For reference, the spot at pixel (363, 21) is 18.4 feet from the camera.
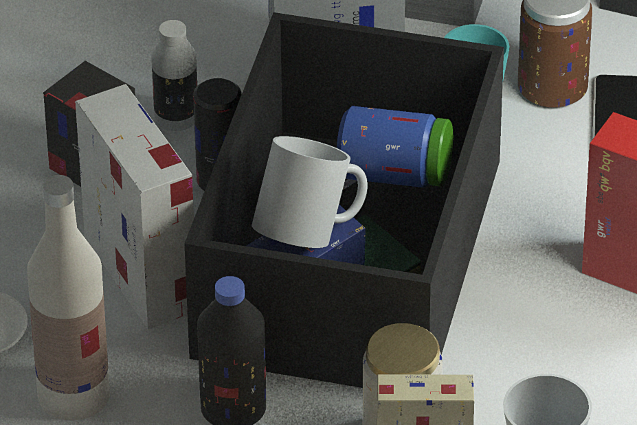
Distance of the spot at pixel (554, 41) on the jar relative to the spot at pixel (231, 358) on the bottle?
about 2.7 feet
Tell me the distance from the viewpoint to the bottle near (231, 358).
about 16.7 feet
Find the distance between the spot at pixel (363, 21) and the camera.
18.4 feet
